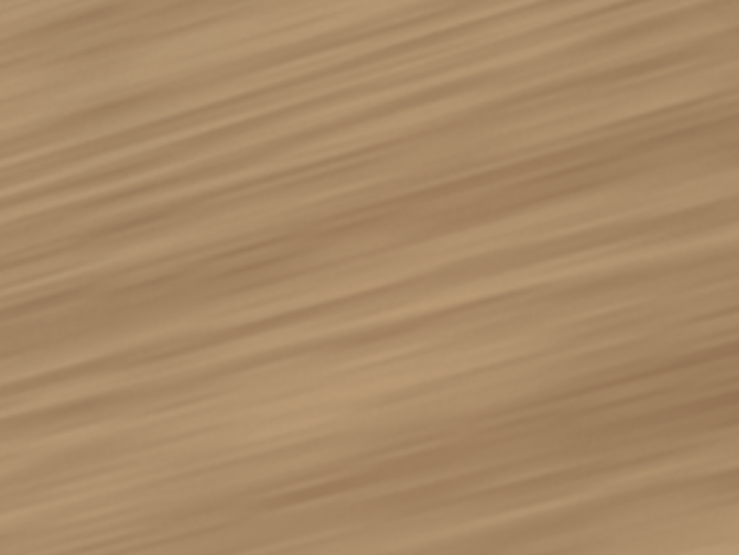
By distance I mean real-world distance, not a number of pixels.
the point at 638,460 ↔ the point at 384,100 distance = 5.2 centimetres
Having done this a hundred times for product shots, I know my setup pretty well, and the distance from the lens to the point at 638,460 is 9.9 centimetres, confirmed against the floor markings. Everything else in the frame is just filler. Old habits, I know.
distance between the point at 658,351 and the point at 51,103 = 7.5 centimetres
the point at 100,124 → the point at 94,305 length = 2.1 centimetres
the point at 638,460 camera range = 9.9 centimetres
